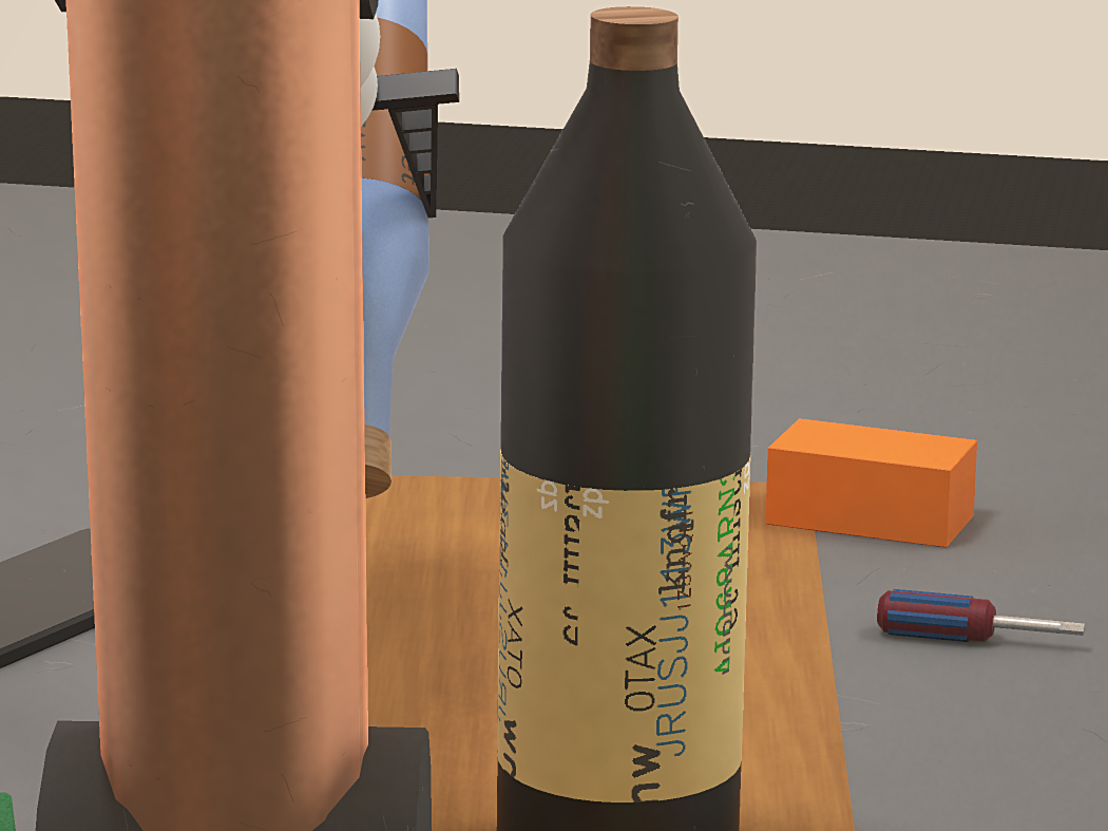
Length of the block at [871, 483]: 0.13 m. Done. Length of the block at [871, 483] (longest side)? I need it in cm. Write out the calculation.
True size = 13.0 cm (given)
Answer: 13.0 cm
